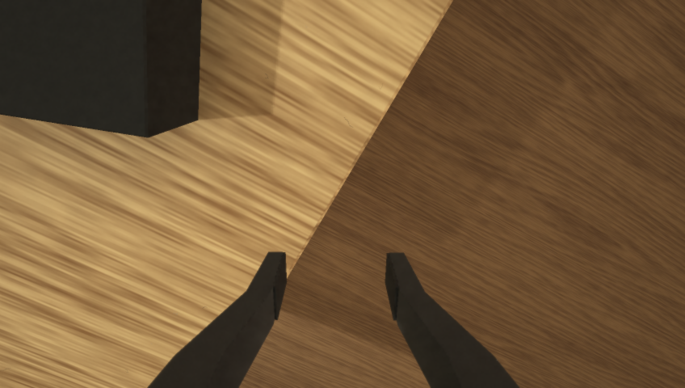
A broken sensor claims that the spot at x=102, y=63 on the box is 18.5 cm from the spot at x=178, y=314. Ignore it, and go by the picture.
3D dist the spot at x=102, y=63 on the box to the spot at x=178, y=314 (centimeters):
15.9
